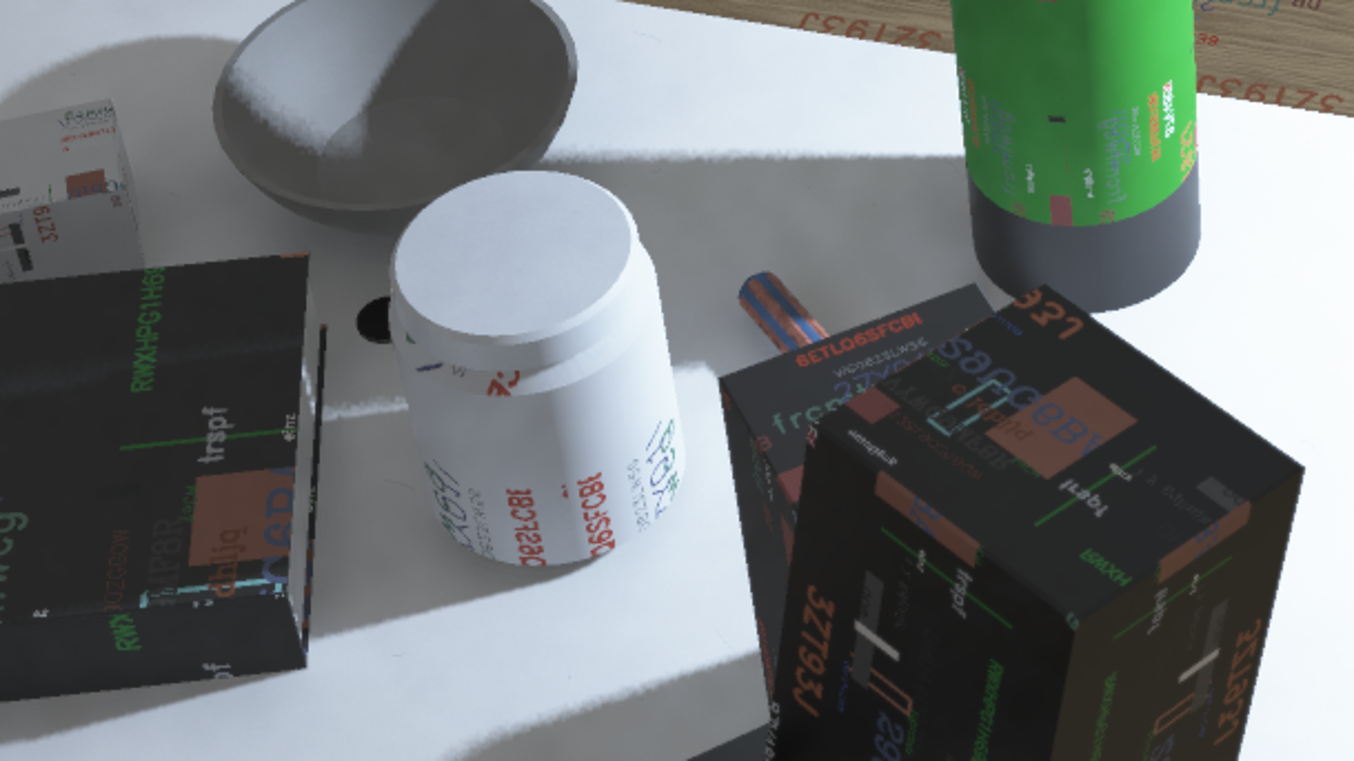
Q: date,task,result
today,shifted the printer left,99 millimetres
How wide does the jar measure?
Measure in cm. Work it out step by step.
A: Depth ≈ 121.0 cm
Edge pixels: (405, 394), (664, 342)
Apparent span = √((664 − 405)² + (394 − 342)²) = 264 px
Focal length ≈ 4070 px
Actual span = depth × apparent span ÷ focal length = 121.0 × 264 ÷ 4070 = 7.8 cm
